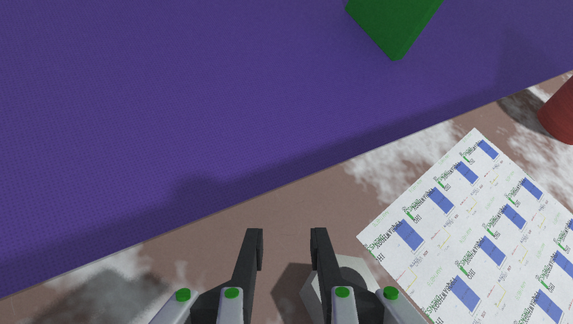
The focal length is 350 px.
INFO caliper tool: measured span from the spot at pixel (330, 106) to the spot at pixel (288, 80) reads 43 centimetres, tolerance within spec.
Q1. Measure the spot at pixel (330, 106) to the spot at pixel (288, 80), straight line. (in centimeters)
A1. 43 centimetres

